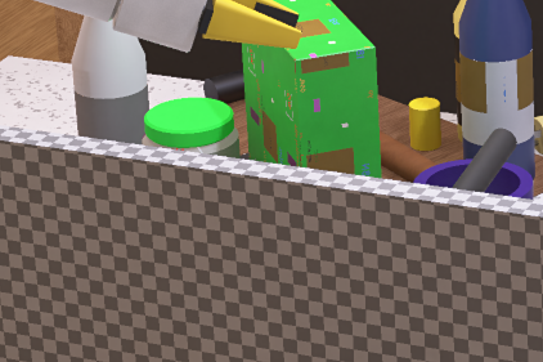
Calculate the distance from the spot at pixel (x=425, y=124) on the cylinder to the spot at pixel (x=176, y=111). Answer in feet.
1 foot.

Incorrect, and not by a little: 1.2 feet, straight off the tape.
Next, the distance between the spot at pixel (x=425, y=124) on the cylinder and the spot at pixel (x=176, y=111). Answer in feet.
1.2 feet.

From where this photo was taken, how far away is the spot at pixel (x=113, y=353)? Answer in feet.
7.9 feet.

